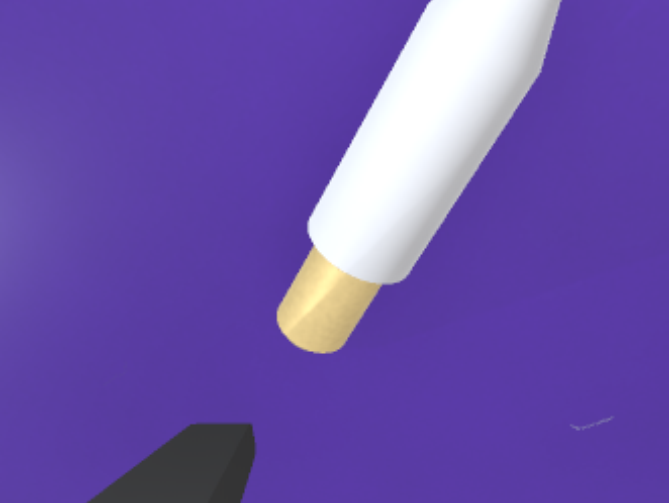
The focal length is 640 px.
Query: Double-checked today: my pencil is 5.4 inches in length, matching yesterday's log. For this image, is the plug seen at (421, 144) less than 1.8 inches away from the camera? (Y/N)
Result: N.
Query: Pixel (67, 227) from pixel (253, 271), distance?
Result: Approximately 0.9 inches.
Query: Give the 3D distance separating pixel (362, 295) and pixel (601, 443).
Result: I get 1.8 inches.
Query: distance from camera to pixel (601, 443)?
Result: That's 3.6 inches.
